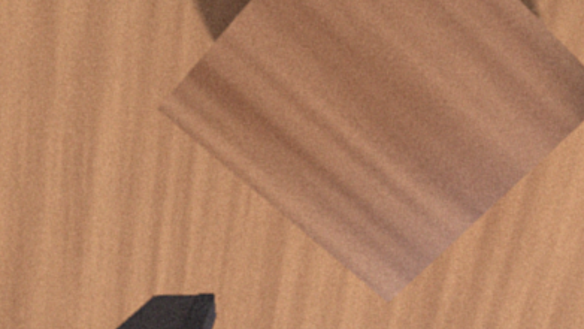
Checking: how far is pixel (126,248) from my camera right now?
The camera sees pixel (126,248) at a depth of 6.8 inches.

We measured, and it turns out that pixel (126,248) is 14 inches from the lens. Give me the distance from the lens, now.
The camera is separated from pixel (126,248) by 14 inches.

